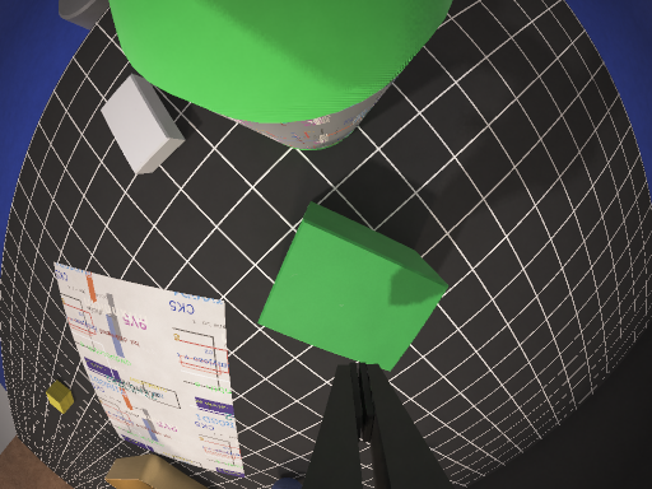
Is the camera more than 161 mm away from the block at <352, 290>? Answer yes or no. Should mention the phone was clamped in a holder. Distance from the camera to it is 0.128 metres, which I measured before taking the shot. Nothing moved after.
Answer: No.
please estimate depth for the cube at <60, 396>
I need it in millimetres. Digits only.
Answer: 230
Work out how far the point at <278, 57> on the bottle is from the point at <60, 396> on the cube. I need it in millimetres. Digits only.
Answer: 501
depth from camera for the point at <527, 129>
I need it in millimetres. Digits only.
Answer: 161
